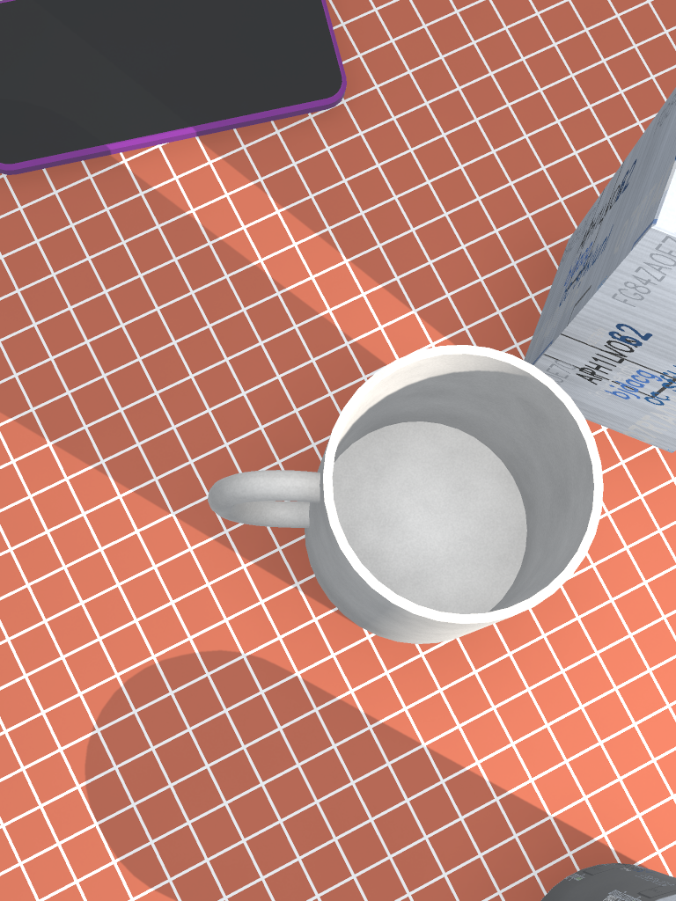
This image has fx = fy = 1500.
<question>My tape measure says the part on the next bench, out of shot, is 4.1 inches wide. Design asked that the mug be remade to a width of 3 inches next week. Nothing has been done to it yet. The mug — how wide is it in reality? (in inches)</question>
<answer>Approx. 3.3 inches.</answer>
